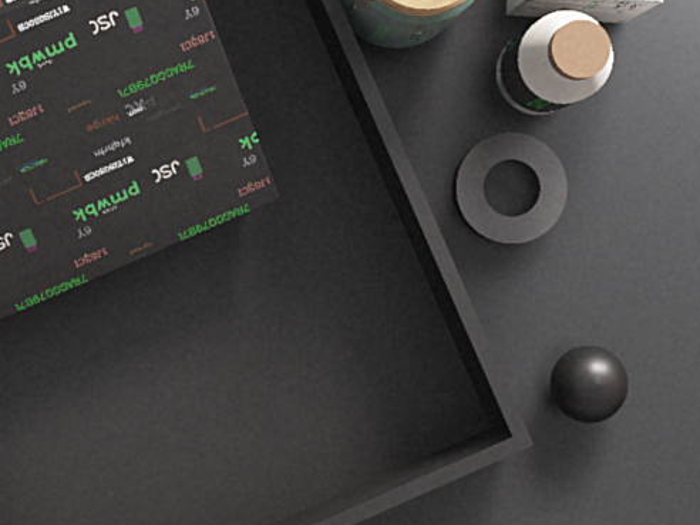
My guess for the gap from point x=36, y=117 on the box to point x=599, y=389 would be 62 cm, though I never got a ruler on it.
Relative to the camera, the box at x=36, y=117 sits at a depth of 106 cm.
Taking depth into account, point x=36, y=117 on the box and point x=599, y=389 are 34 cm apart.
